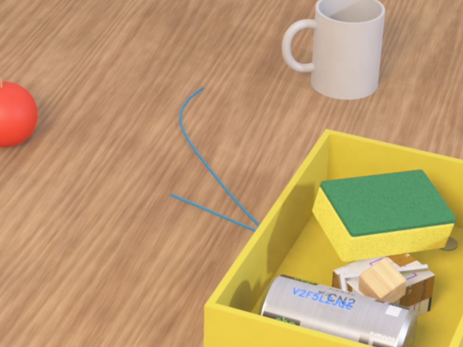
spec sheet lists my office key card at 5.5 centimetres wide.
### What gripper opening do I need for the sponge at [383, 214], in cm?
7.7 cm

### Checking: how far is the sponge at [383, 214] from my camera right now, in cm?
118.7 cm

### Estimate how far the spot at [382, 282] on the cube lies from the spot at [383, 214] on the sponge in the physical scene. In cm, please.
7.8 cm

